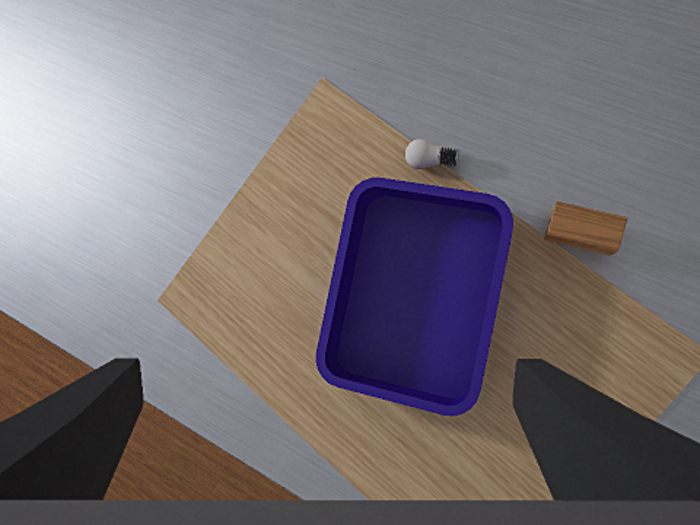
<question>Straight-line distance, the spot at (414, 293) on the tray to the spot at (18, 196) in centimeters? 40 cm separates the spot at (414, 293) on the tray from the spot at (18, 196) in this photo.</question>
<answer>40 cm.</answer>
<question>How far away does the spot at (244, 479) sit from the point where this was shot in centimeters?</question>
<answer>Roughly 128.9 cm.</answer>
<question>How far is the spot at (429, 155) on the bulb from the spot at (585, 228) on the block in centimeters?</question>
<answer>Roughly 12.2 cm.</answer>
